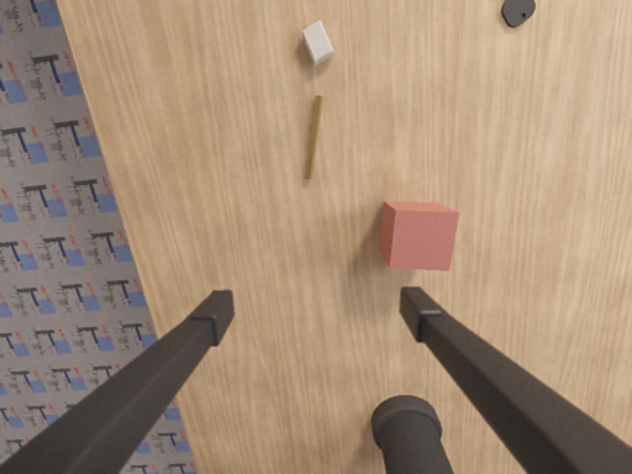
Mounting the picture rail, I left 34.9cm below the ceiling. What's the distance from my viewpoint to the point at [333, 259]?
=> 31.7cm
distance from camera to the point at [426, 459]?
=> 29.1cm
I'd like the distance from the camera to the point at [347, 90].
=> 26.9cm
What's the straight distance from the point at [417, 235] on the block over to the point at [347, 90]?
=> 15.6cm
